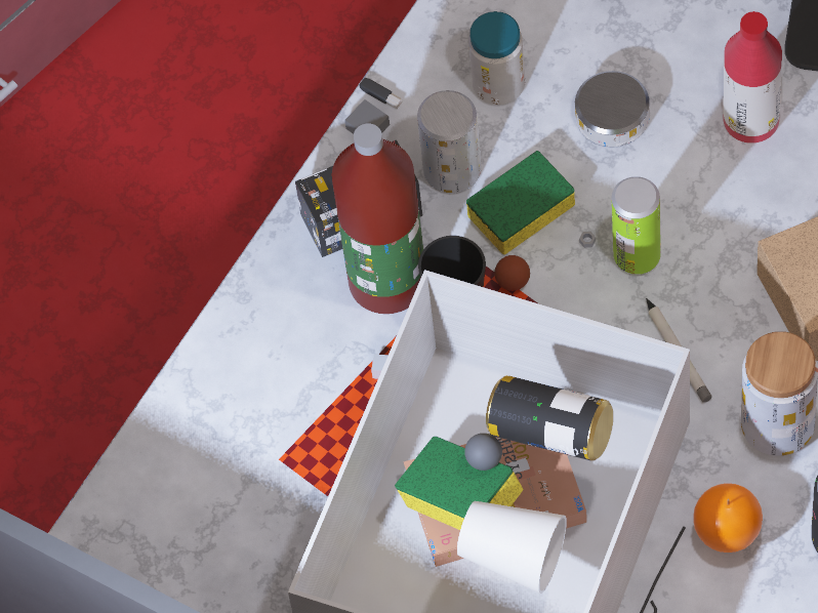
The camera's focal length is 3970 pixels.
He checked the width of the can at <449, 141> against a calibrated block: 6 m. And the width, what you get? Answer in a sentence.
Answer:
It looks closer to 6 cm, so I'd double-check that 6 m.
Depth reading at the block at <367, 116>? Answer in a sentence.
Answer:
Its depth is about 452 cm.
